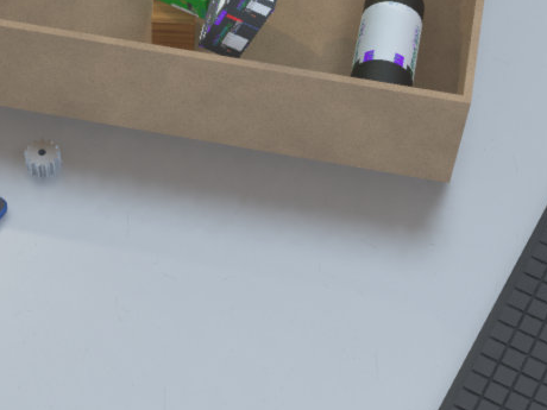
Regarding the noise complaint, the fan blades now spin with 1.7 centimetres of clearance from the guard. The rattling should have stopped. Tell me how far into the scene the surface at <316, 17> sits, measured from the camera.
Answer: 148 centimetres
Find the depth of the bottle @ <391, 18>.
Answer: 140 centimetres
